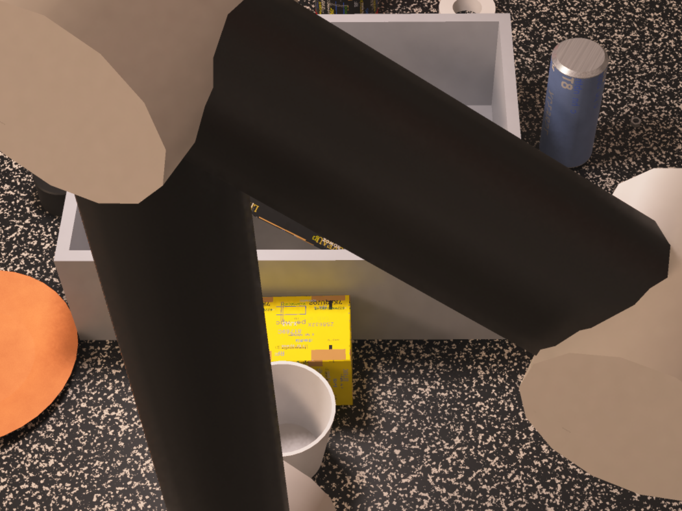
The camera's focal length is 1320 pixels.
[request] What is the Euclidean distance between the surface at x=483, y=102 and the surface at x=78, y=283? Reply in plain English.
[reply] They're about 0.473 m apart.
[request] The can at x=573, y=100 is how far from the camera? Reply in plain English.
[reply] Its depth is about 1.231 m.
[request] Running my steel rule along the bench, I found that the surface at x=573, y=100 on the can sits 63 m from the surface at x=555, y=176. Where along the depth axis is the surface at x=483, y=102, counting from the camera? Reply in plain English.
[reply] The camera is 1.36 m from the surface at x=483, y=102.
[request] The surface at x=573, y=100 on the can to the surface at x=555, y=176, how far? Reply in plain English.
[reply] 63 m can't be right. It looks like about 0.694 m.
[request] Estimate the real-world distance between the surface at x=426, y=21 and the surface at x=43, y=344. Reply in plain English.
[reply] Around 0.473 m, point to point.
